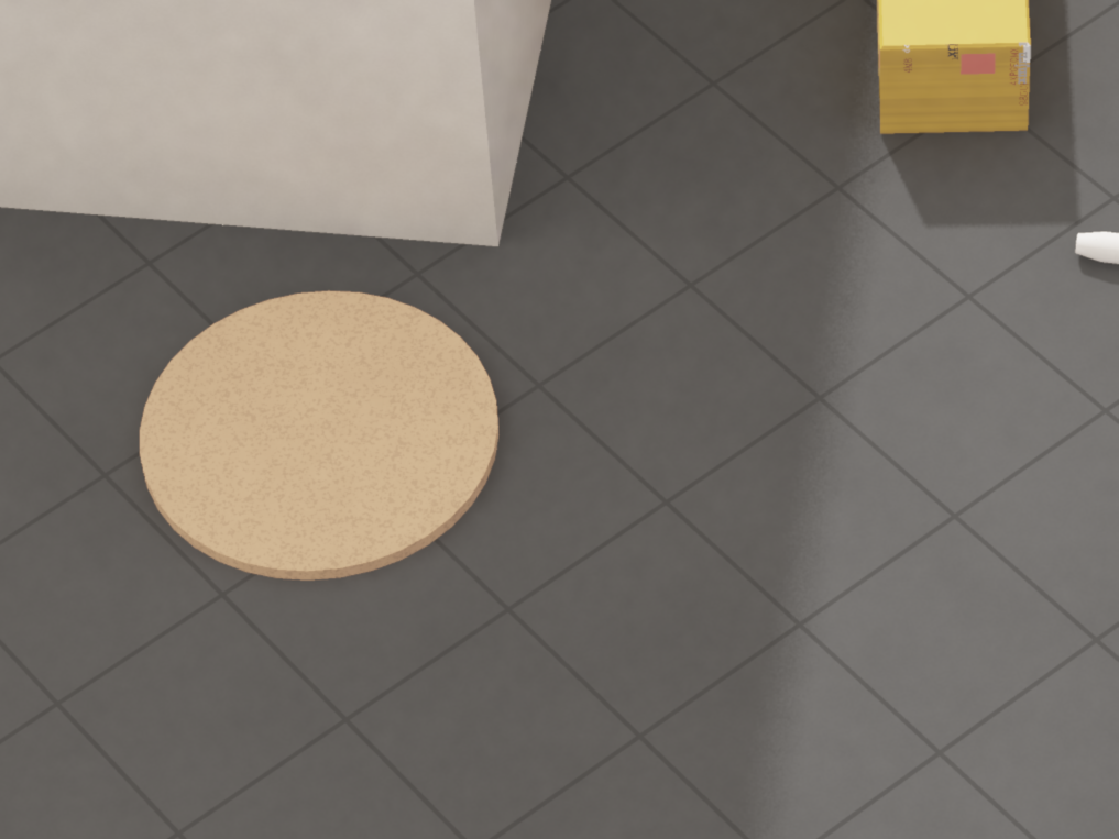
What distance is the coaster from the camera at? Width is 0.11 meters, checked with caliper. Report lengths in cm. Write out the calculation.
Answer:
True span = 11.0 cm, as given
Endpoints: (145, 472), (494, 398)
Apparent span = sqrt((494 - 145)**2 + (472 - 398)**2) = 357 px
Focal length ~ 4690 px
Depth = focal length * true span / apparent span = 4690 * 11.0 / 357 = 144.5 cm
